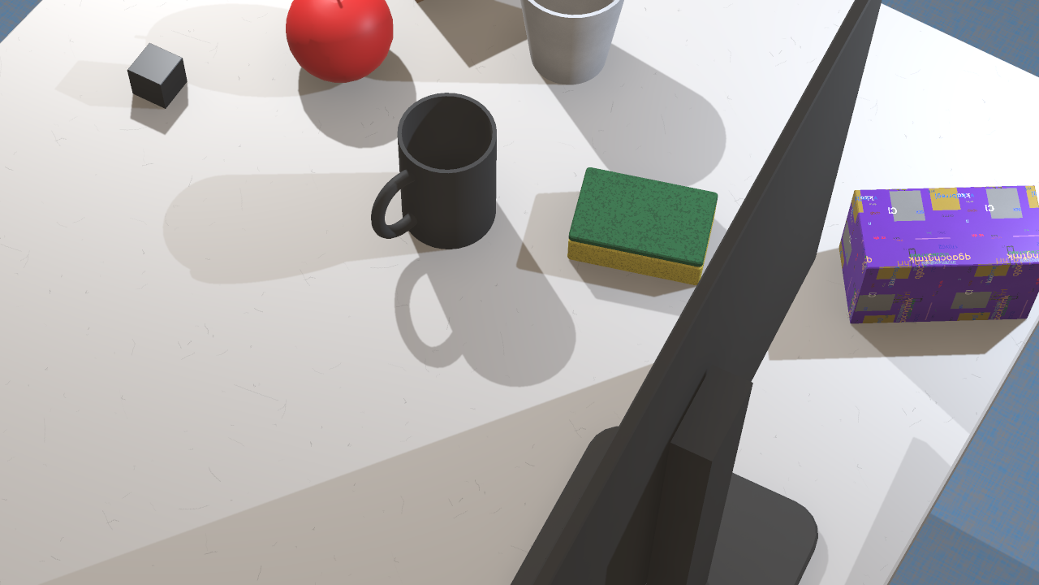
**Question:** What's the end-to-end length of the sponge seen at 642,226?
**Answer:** 0.1 m

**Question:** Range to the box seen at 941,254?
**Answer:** 1.42 m

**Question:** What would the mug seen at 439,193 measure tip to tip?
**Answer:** 0.12 m

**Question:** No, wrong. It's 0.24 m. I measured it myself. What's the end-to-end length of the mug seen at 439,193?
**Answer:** 0.24 m

